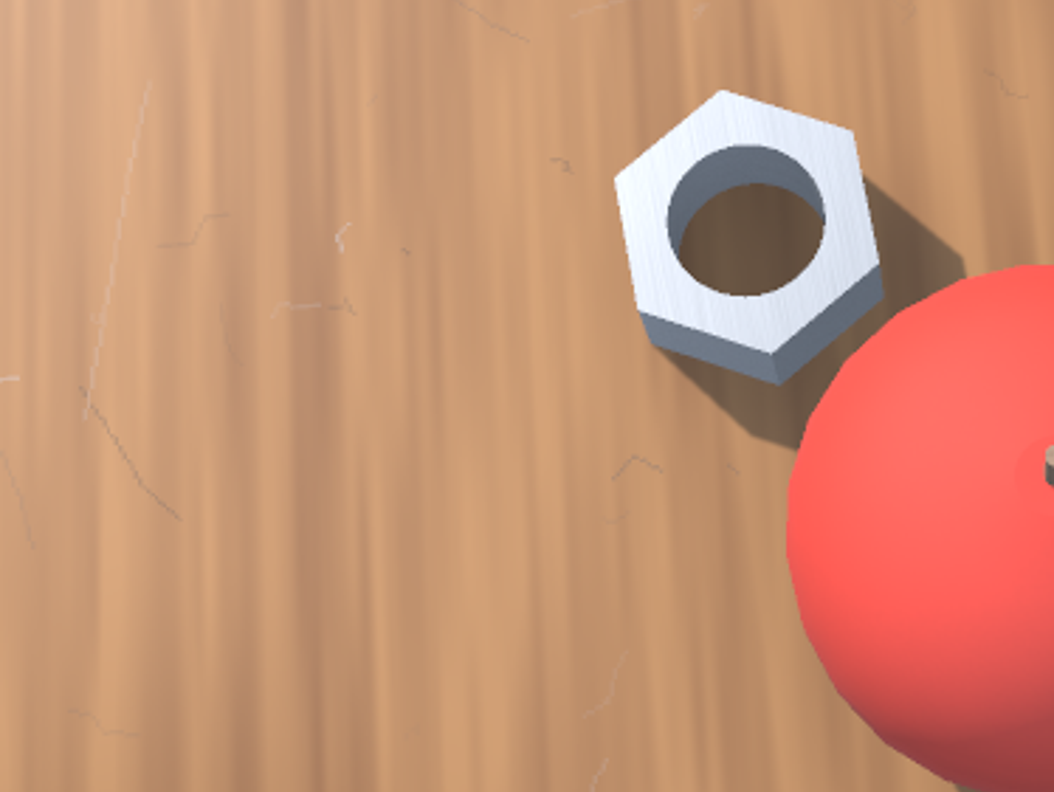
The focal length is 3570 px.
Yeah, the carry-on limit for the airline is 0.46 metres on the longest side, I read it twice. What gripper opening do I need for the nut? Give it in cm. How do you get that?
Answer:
Distance from the camera ≈ 46.8 cm
Endpoints: (629, 262), (866, 214)
Span in pixels = √((866 - 629)² + (262 - 214)²) = 242 px
Physical span = distance from the camera × span in pixels / focal length = 46.8 × 242 / 3570 = 3.2 cm
